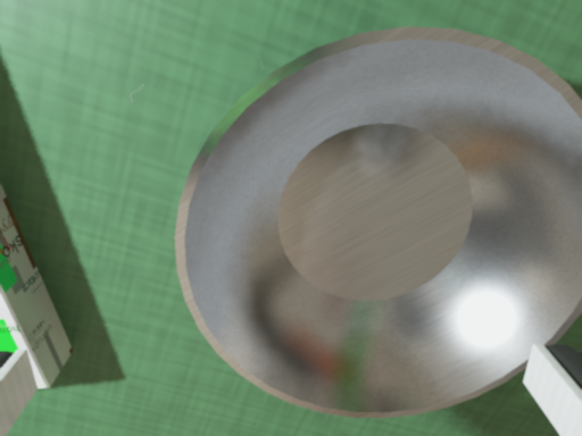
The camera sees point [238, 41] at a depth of 14.8 cm.
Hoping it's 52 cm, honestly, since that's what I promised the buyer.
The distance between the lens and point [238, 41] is 14.8 cm.
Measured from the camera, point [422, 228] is 17.3 cm away.
